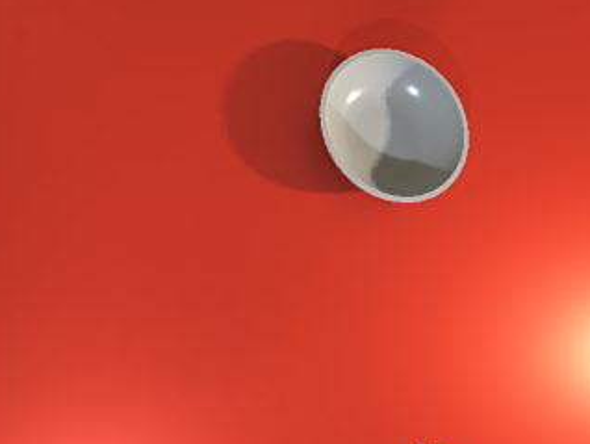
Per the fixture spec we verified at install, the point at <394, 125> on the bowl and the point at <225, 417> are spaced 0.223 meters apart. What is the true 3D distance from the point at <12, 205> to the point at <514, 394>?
0.374 meters

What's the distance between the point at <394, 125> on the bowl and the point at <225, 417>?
0.223 meters

